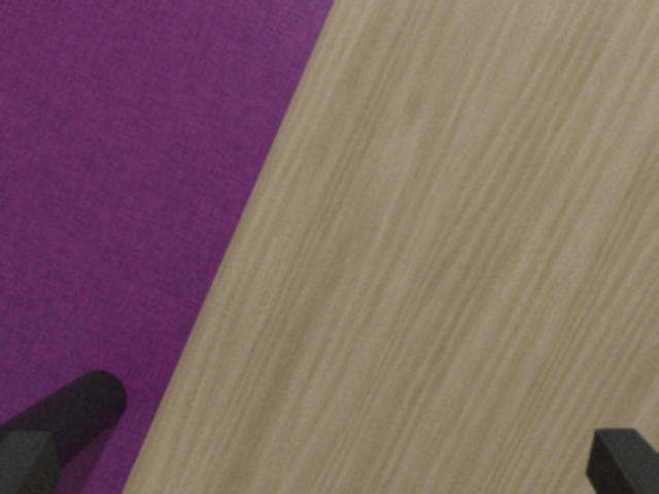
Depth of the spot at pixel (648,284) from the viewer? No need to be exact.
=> 14 centimeters
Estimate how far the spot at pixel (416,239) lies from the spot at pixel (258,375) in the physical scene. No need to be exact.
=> 5 centimeters
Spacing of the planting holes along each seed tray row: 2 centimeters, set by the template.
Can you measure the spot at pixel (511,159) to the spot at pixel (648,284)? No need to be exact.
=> 4 centimeters
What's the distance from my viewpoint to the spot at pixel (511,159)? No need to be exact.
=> 14 centimeters
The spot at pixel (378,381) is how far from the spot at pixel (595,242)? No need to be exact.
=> 6 centimeters
